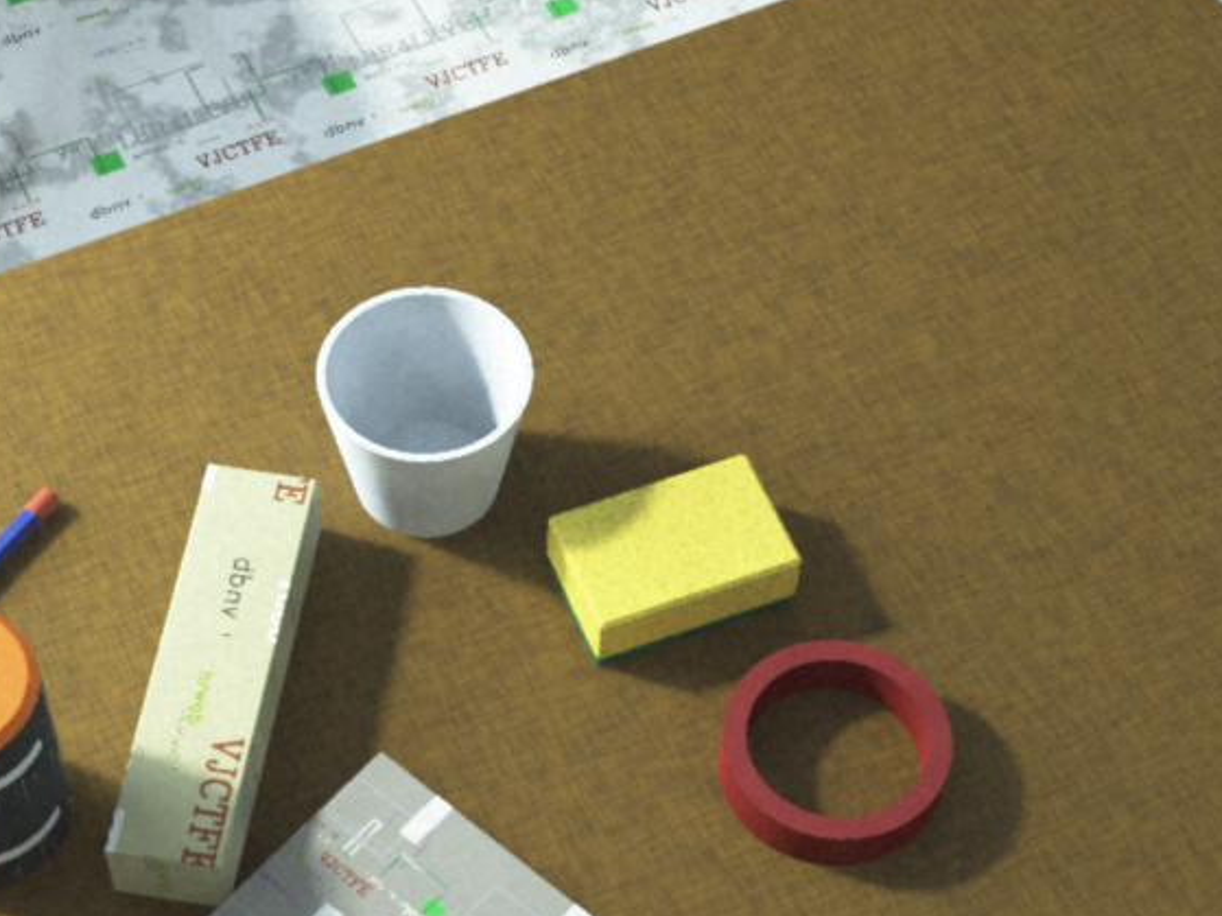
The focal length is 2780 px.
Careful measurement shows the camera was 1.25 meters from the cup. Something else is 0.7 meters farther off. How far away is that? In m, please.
1.95 meters

